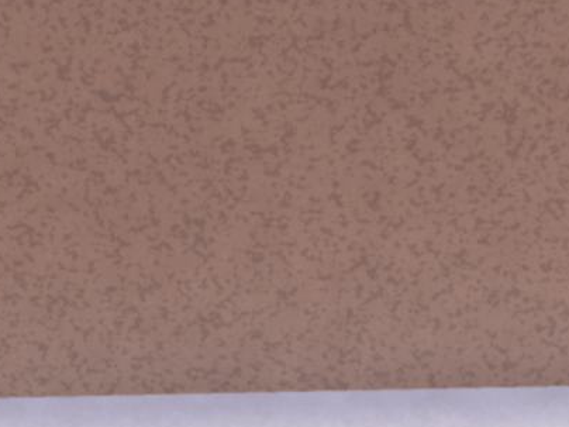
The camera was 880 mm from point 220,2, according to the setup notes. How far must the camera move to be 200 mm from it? 680 mm
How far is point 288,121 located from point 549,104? roughly 77 mm
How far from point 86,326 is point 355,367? roughly 85 mm
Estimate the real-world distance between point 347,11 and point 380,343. roughly 120 mm
